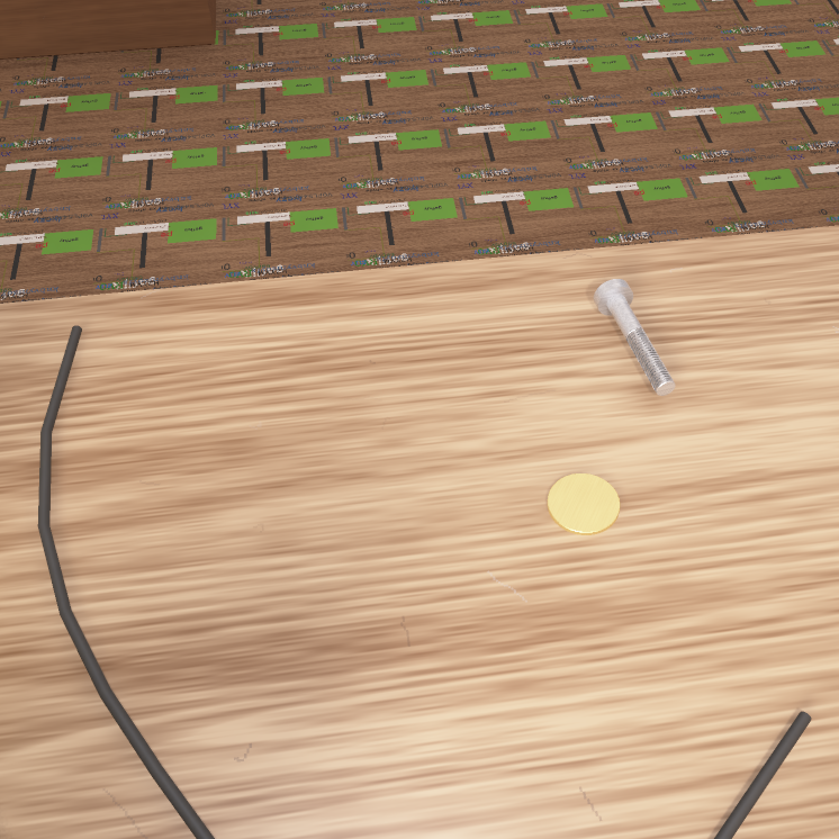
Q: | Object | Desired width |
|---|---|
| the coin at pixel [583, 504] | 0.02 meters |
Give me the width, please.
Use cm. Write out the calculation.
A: Distance: about 37.0 cm
Edges: (548, 504), (619, 504)
Apparent size = 619 - 548 = 71 px
Focal length: about 1070 px
Actual size = distance * apparent size / focal length = 37.0 * 71 / 1070 = 2.5 cm
